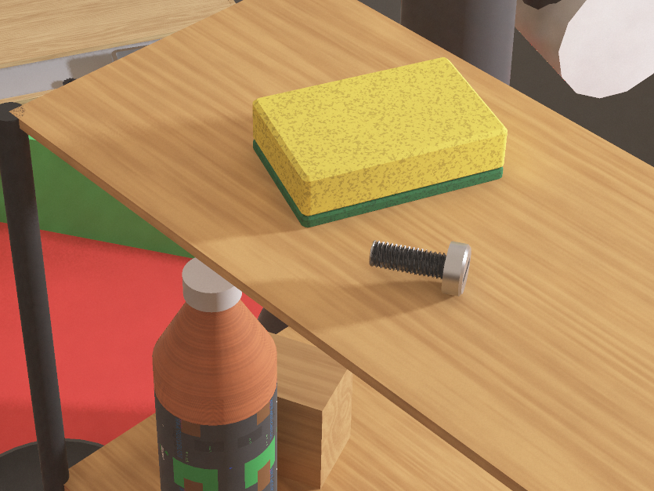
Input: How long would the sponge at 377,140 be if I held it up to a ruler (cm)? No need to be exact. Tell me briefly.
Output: It's about 11 cm long.
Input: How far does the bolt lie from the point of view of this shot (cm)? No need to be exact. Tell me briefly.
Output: About 69 cm.
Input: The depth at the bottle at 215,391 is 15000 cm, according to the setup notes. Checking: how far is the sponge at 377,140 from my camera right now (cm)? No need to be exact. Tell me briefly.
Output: Somewhere near 73 cm.
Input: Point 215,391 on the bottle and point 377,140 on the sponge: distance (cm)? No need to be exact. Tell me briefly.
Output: 18 cm or so.
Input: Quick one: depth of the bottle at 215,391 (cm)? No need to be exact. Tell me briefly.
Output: About 82 cm, going by the photo. Is 15000 cm a typo?
